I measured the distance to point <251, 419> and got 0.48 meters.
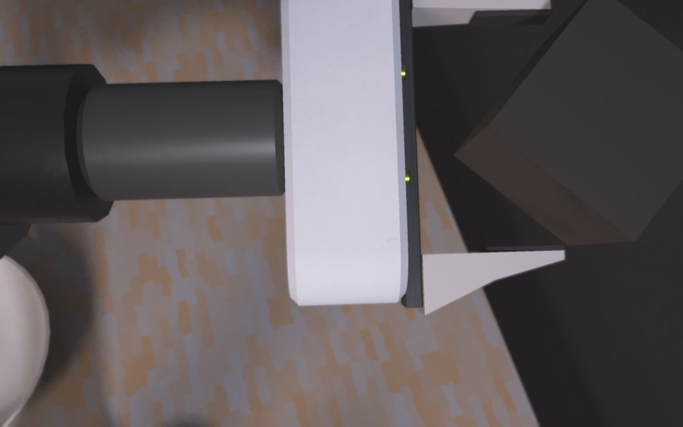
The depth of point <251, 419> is 0.48 meters.
